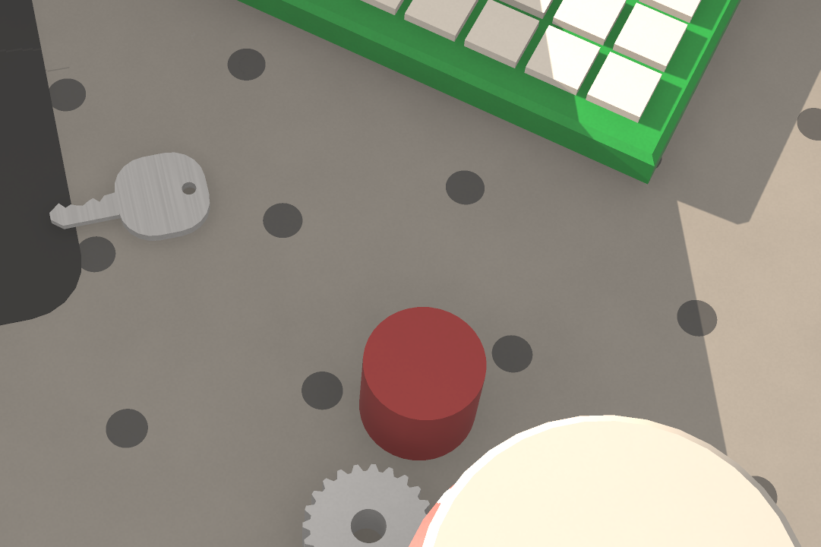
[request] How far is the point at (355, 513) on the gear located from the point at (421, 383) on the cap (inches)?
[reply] Approximately 1.4 inches.
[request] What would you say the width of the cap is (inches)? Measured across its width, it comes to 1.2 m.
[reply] 1.2 m can't be right. It looks like about 1.2 inches.
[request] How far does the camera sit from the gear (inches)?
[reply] Approximately 17 inches.
